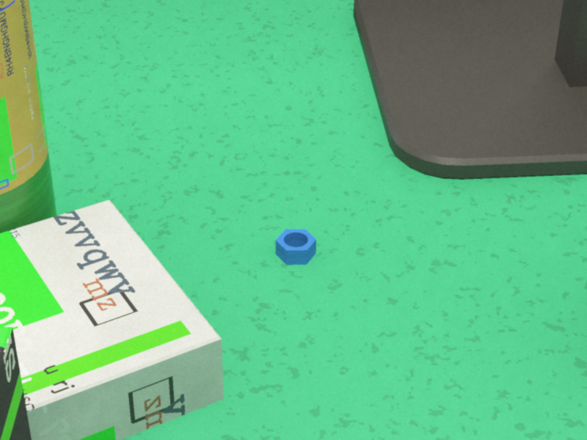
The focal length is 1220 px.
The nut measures 1.4 centimetres across.
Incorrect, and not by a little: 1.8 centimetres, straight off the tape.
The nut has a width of 1.8 centimetres.
